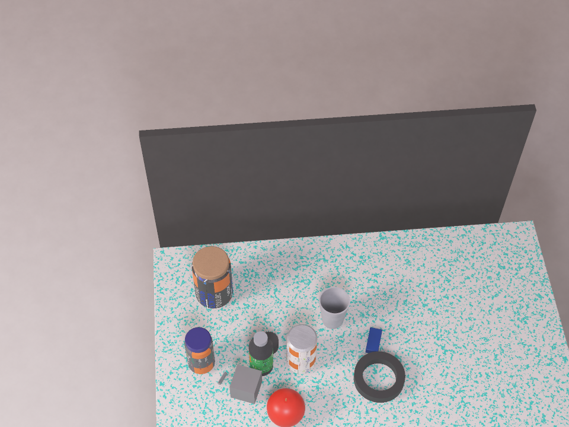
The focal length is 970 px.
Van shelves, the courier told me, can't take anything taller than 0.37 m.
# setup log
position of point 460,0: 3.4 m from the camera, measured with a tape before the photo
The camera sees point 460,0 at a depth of 3.4 m.
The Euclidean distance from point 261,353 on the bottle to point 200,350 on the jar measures 0.12 m.
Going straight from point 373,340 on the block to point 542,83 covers 1.5 m.
